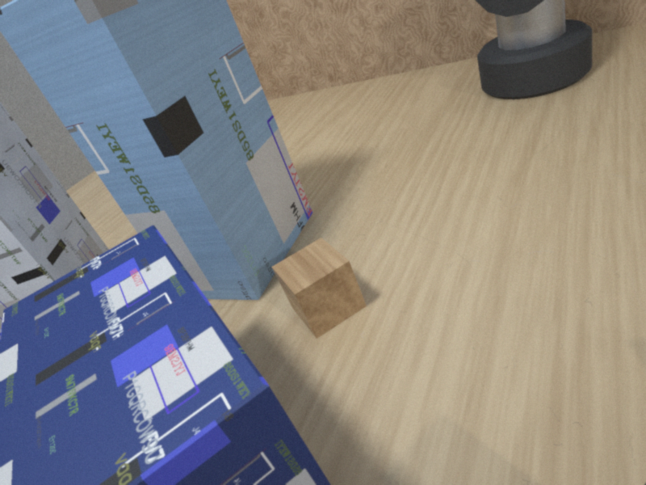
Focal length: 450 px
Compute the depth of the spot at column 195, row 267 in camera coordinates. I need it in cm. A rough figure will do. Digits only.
27
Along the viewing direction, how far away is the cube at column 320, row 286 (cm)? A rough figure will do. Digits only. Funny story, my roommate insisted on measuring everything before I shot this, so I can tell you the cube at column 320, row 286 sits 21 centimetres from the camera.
21
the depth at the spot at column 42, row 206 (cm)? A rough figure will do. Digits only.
27
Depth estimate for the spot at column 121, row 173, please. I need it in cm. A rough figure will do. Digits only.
23
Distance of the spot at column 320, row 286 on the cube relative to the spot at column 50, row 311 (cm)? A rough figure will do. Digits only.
11
